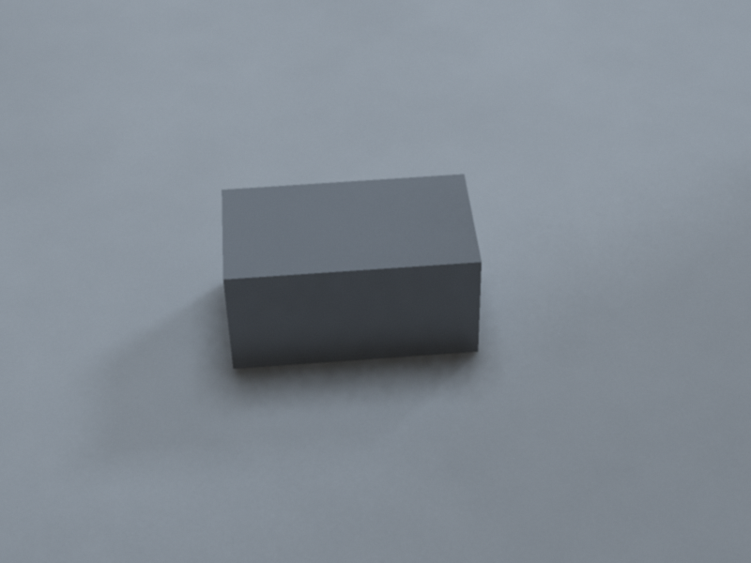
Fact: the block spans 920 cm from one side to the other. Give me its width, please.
That 920 cm doesn't fit this picture. I'd estimate 5.9 cm.
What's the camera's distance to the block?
36.1 cm.
